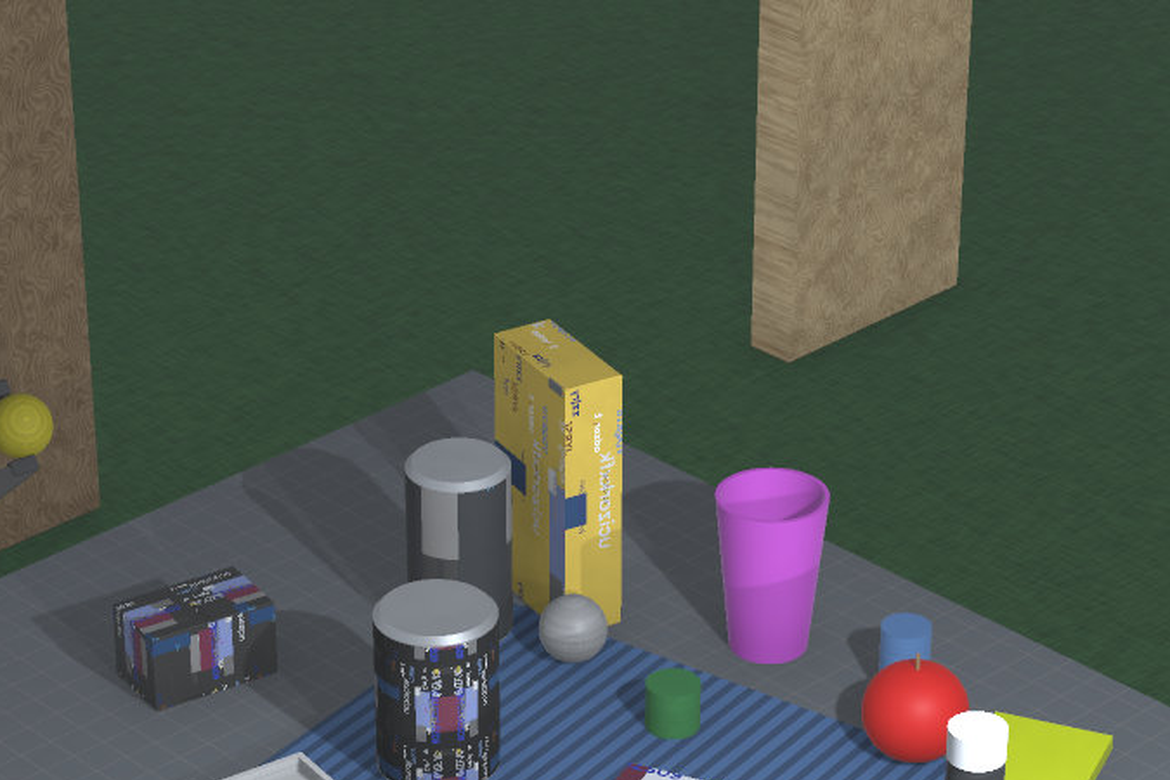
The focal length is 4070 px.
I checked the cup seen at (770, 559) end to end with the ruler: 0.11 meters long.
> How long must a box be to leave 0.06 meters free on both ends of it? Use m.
0.23 meters.
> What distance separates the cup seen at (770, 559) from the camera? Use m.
2.27 meters.
